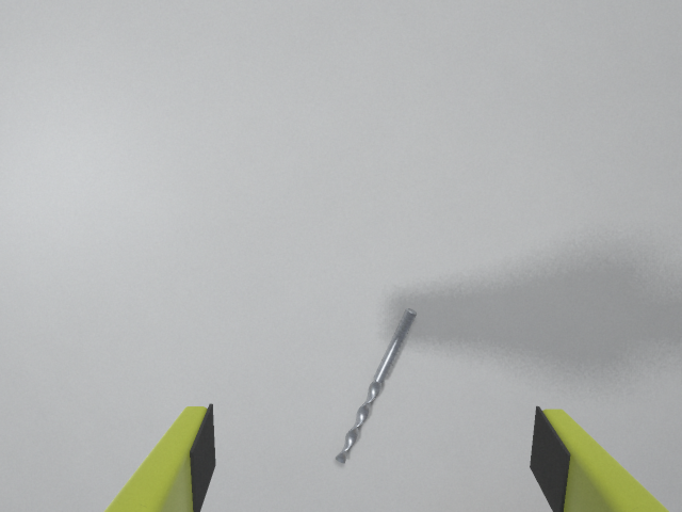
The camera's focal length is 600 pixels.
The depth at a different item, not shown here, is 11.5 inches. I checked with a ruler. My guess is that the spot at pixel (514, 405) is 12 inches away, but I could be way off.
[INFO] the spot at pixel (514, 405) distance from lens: 9.4 inches
